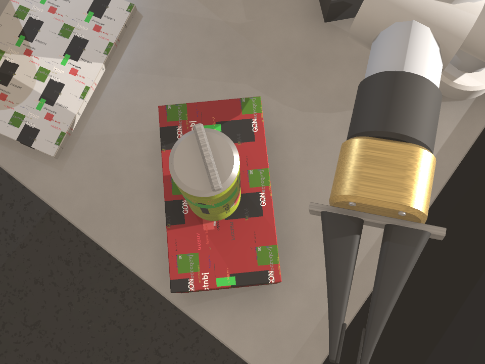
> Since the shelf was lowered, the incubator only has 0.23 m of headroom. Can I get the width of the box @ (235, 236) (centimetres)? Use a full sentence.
The span of the box @ (235, 236) from edge to edge is 10.6 centimeters.
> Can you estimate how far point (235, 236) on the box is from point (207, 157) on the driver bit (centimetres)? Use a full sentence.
The segment joining point (207, 157) on the driver bit and point (235, 236) on the box has a length of 14.8 centimeters.
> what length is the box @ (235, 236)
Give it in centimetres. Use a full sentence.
The span of the box @ (235, 236) along its longest direction is 19 centimeters.
